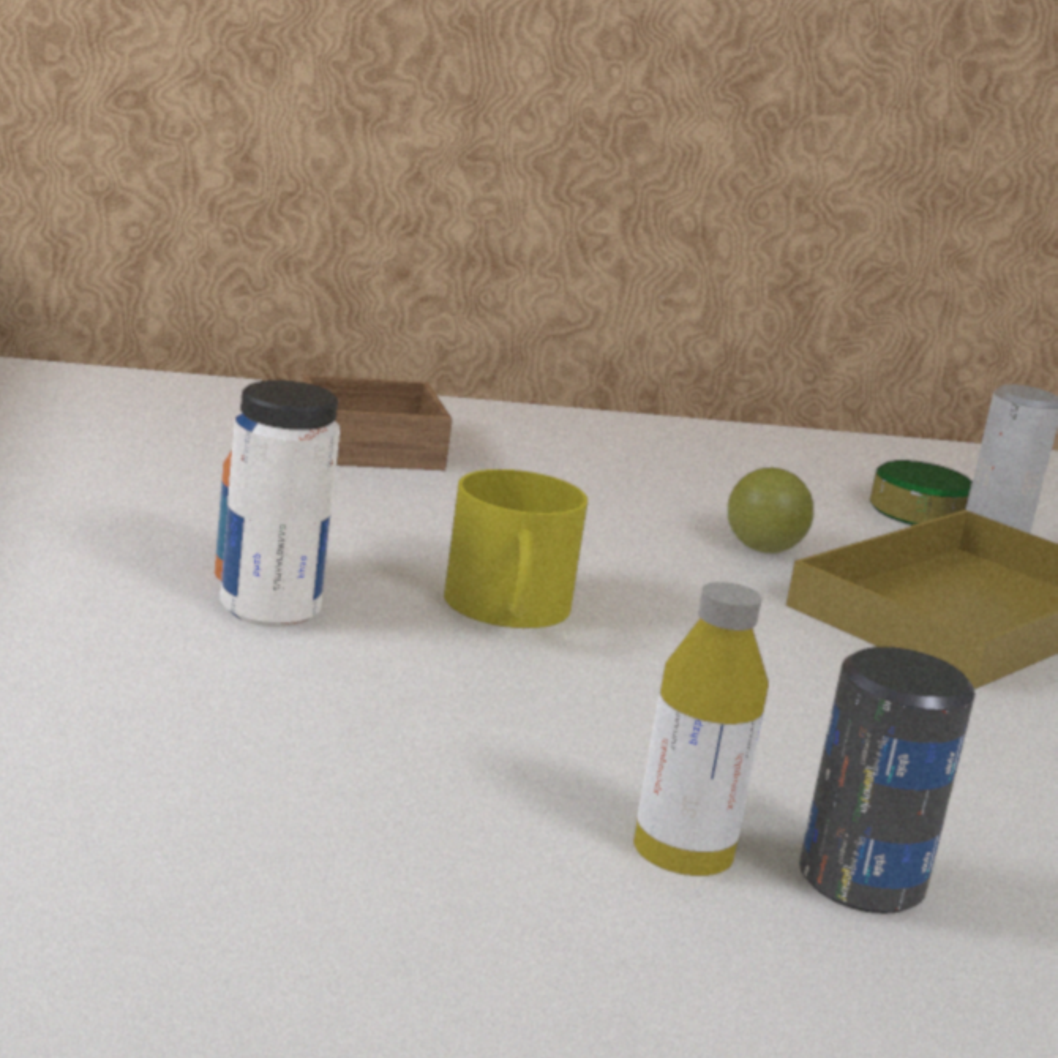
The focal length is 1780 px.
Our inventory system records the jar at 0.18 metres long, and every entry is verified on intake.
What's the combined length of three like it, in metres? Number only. 0.54
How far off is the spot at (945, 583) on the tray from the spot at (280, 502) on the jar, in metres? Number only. 0.632
